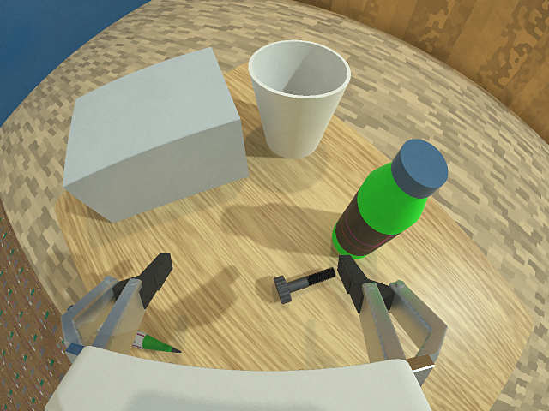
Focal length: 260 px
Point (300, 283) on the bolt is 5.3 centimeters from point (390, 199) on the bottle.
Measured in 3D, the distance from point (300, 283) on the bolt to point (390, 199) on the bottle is 5.3 centimeters.
